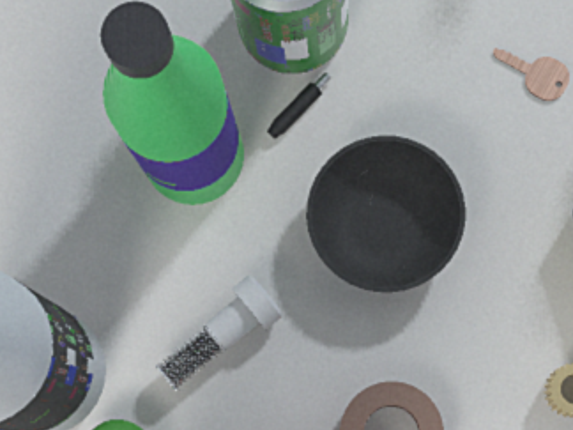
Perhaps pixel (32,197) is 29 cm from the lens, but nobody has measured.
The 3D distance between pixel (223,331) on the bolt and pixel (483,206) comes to 17.1 cm.
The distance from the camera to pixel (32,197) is 86.1 cm.
